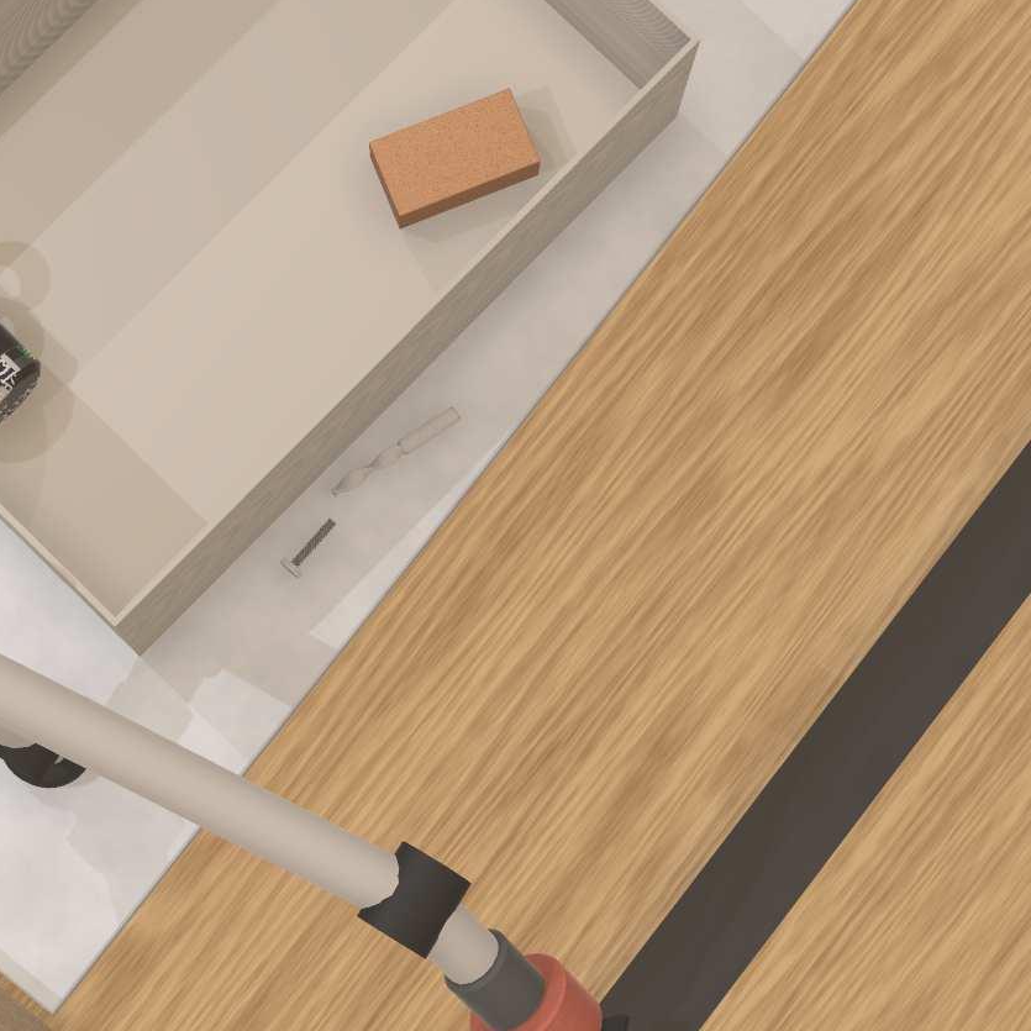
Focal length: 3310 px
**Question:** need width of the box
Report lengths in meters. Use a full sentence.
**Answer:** In reality, the box is 0.07 meters wide.

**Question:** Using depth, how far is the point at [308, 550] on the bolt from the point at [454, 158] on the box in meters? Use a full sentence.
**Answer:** The segment joining the point at [308, 550] on the bolt and the point at [454, 158] on the box has a length of 0.32 meters.

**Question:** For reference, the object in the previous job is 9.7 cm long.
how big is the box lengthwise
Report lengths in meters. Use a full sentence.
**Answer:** Along its longest axis, the box measures 0.12 meters.

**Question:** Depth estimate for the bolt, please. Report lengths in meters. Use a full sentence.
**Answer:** The depth of the bolt is 2.55 meters.

